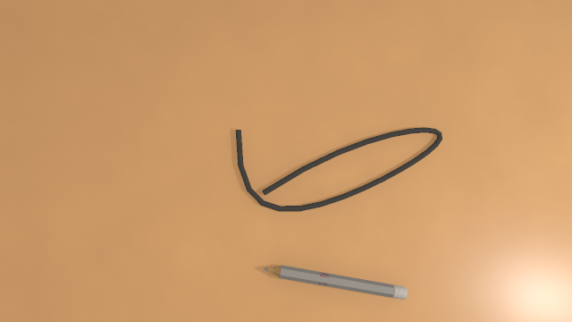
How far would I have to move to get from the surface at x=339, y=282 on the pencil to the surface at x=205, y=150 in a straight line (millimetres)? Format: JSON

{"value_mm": 145}

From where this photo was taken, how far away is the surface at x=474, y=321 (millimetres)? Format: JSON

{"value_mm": 363}

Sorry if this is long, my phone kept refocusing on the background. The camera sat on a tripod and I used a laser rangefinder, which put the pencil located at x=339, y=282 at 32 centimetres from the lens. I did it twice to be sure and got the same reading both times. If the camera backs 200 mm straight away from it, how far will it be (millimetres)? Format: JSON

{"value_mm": 520}

